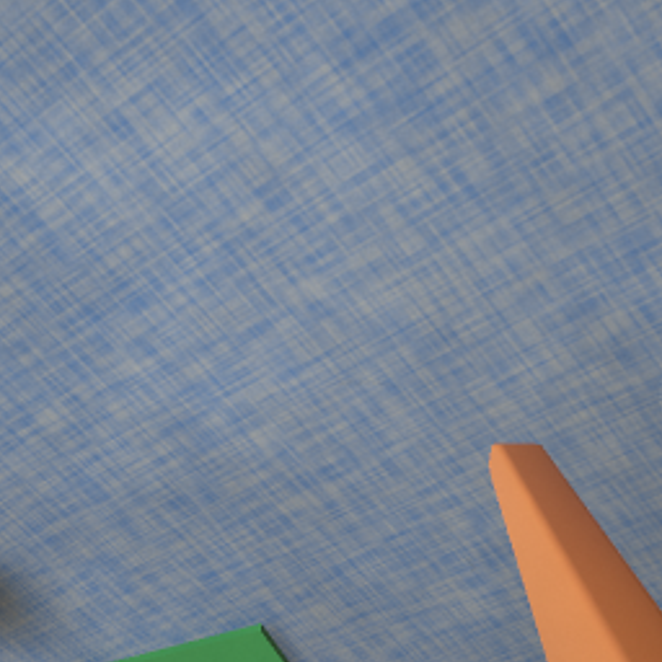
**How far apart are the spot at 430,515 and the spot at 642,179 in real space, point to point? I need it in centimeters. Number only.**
9.8

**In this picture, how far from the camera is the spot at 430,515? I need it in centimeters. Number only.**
26.3

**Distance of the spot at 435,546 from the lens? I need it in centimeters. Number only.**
26.9

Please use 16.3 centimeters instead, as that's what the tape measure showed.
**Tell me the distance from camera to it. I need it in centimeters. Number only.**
16.3

